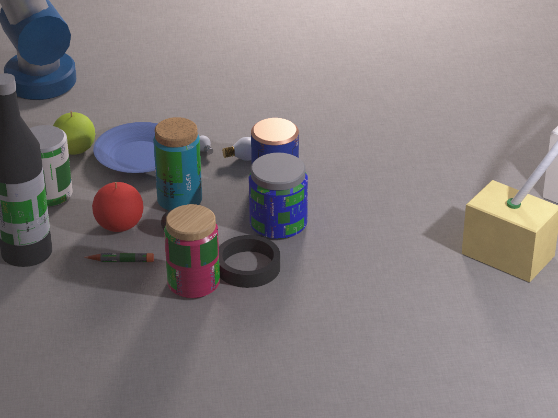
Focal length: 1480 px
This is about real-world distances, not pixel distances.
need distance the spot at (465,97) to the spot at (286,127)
0.4 metres
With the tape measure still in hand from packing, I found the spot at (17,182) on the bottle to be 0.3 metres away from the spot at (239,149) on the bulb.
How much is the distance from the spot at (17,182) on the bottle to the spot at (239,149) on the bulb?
0.3 metres
